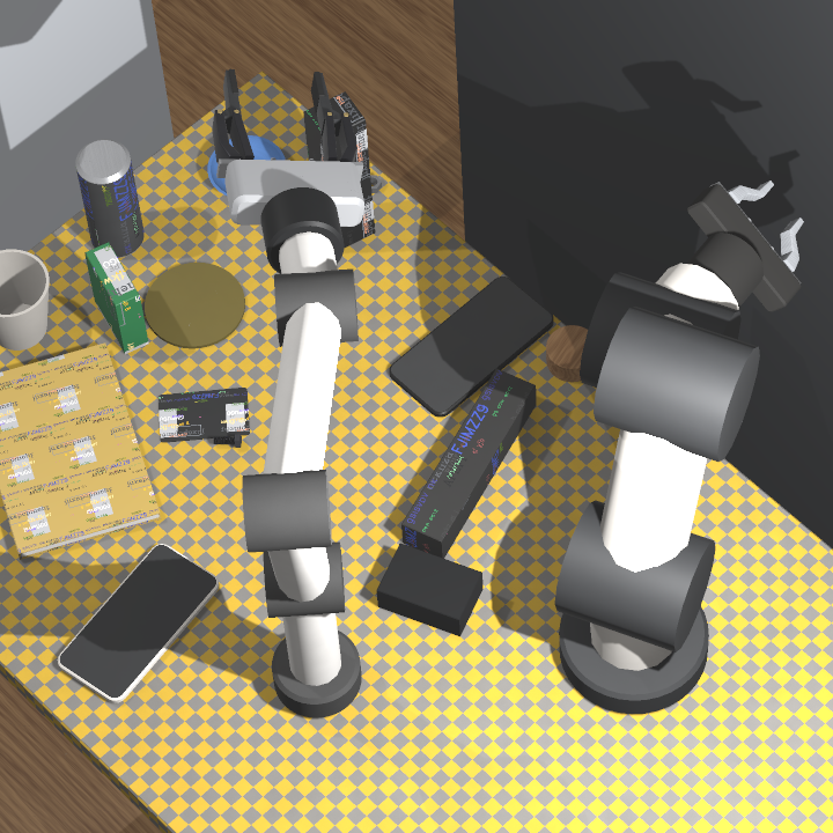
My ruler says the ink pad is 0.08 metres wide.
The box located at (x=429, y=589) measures 0.06 metres across.
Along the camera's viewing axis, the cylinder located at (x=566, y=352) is 3.42 metres out.
